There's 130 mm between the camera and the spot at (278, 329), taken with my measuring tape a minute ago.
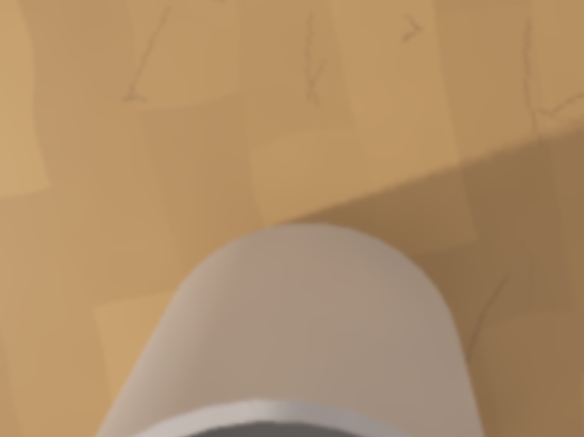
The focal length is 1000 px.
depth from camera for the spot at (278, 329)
130 mm.

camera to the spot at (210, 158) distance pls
The depth is 181 mm.

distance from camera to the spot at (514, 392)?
The depth is 188 mm.

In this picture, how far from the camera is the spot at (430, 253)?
Depth: 182 mm.

